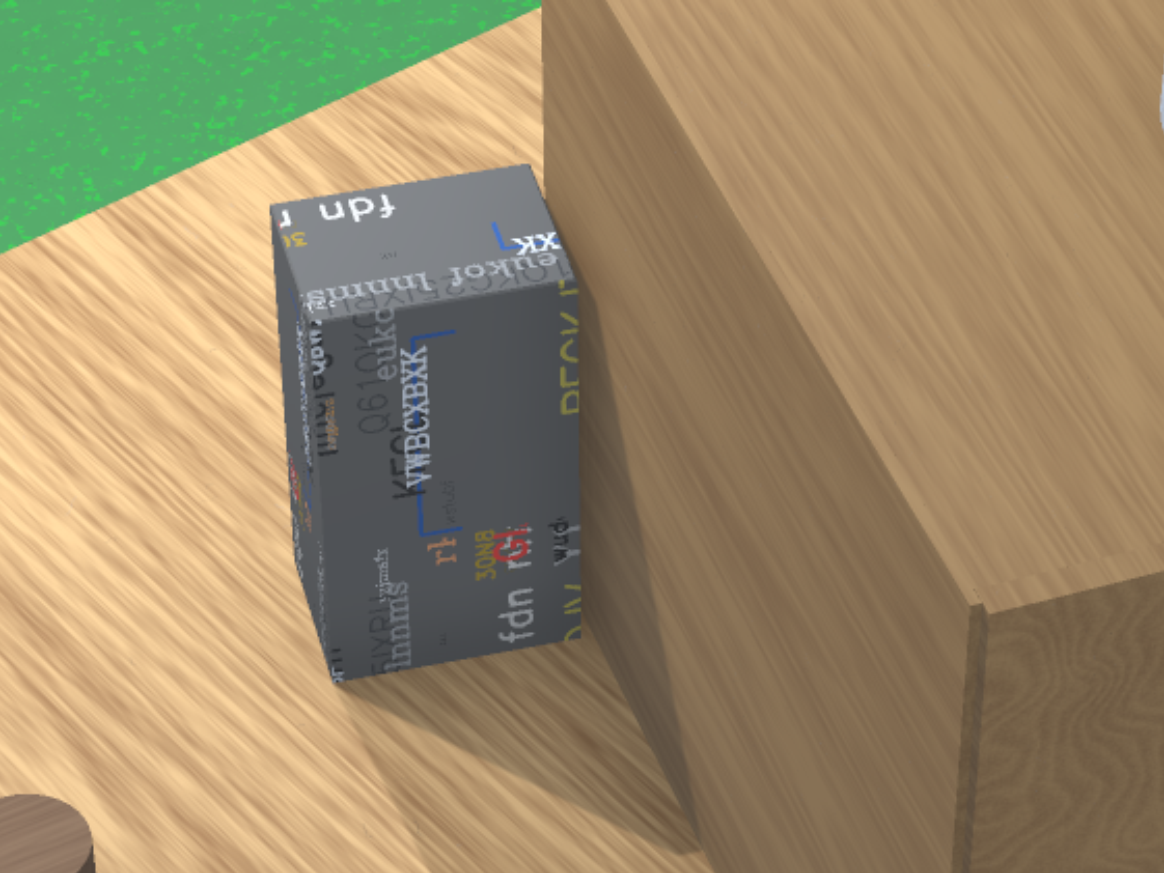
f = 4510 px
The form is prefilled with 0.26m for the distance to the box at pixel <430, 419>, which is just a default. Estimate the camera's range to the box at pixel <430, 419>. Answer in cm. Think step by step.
Actual size: about 18.0 cm
Edges: (418, 182), (451, 660)
Apparent size = sqrt((451 - 418)^2 + (660 - 182)^2) = 479 px
Distance from the camera = focal length * actual size / apparent size = 4510 * 18.0 / 479 = 169.5 cm
